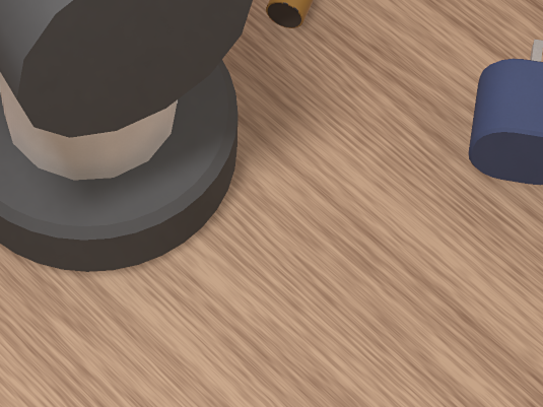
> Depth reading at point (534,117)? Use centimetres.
69.8 cm
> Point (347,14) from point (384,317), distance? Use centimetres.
15.6 cm
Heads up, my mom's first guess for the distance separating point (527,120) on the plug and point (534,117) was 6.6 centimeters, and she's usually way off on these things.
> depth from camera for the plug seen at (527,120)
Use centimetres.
69.7 cm
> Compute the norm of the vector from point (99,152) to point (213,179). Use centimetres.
5.1 cm
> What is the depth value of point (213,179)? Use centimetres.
68.7 cm
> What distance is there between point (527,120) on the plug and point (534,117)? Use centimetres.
0.3 cm
